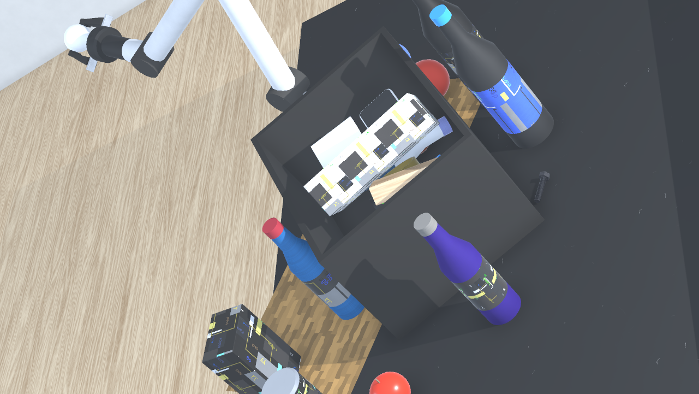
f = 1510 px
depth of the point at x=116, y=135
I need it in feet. 17.6 ft
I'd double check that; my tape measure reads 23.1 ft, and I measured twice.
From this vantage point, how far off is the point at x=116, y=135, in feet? 23.1 ft
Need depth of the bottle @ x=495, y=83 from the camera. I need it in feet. 10.3 ft
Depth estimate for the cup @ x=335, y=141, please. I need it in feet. 10.8 ft
